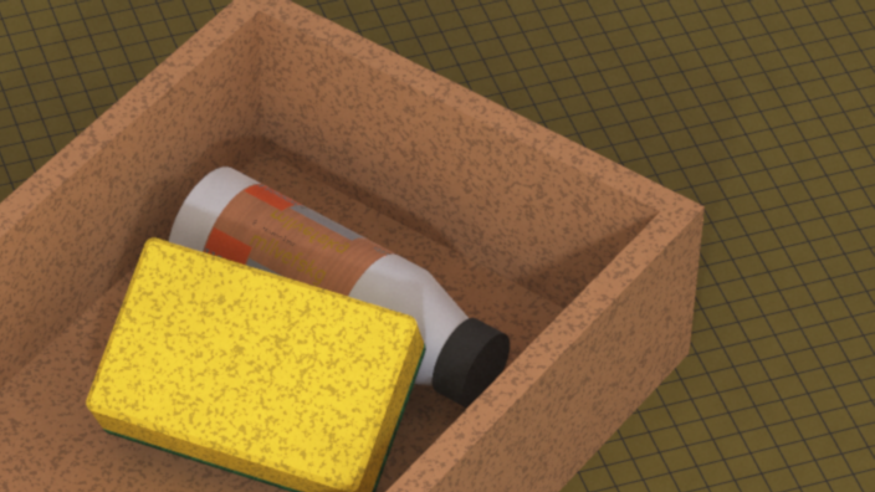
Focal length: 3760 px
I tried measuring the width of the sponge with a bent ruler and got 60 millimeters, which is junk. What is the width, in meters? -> About 0.07m
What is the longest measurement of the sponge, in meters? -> About 0.11m
